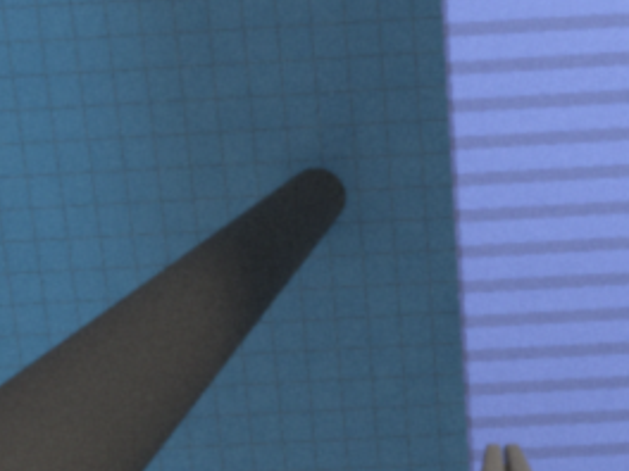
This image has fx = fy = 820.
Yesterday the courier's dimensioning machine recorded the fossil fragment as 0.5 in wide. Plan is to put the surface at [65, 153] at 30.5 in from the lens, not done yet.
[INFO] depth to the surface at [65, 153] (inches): 51.3
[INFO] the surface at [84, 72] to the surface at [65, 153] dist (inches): 5
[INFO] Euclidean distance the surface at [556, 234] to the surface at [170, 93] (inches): 40.7
